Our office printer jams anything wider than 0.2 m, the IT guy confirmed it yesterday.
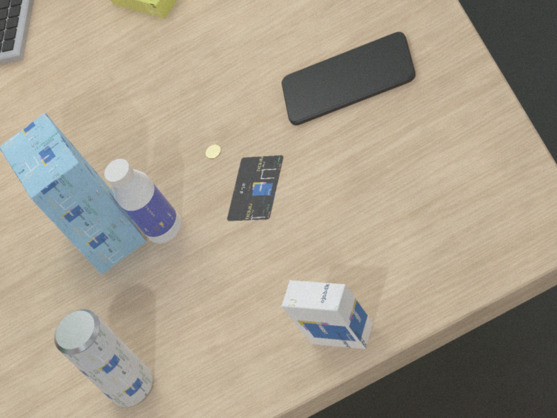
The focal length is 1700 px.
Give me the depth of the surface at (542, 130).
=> 2.9 m.
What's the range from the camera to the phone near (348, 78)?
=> 1.97 m.
